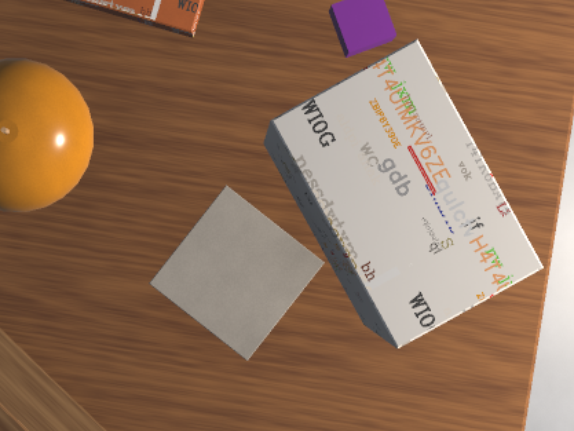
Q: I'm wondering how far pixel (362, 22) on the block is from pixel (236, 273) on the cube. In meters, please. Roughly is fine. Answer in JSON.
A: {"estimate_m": 0.14}
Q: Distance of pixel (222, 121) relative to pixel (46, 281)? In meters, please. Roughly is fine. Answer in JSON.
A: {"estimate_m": 0.12}
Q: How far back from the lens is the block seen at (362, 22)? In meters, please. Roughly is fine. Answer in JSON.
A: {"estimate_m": 0.79}
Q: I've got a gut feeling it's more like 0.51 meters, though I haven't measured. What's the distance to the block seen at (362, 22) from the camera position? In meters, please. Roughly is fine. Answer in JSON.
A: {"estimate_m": 0.79}
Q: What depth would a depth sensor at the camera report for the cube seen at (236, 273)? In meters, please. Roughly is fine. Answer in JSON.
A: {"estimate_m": 0.76}
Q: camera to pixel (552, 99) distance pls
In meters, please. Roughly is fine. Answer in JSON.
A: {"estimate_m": 0.82}
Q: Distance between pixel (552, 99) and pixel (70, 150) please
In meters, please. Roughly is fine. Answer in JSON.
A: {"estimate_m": 0.24}
